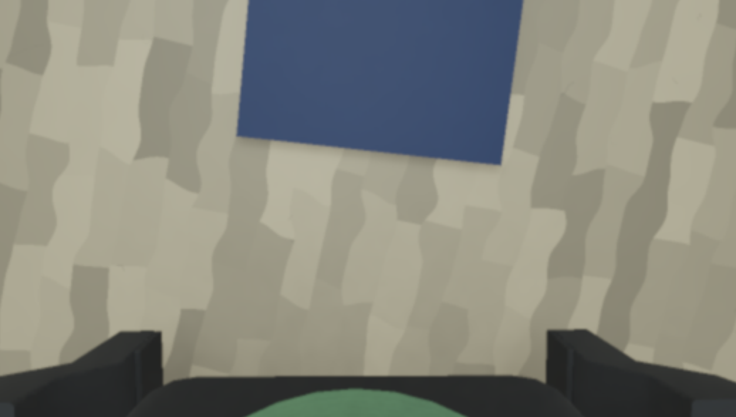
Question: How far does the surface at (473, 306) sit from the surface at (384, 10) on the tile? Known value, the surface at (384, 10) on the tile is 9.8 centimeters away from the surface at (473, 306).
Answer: 9.8 centimeters

